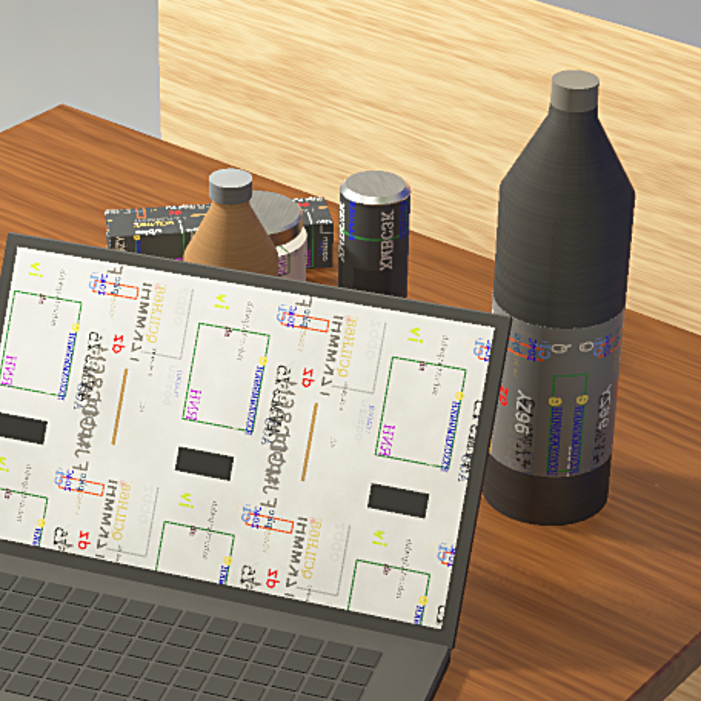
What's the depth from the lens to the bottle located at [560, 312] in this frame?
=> 1.53 meters.
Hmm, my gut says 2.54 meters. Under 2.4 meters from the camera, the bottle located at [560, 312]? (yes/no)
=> Yes.
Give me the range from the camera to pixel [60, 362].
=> 1.55 meters.
